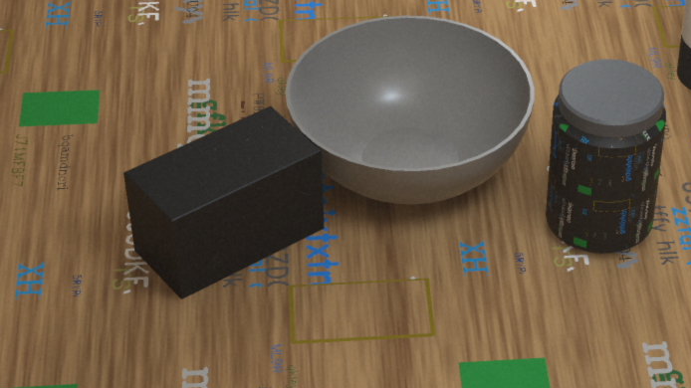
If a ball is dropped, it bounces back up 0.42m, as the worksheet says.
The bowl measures 0.18m across.
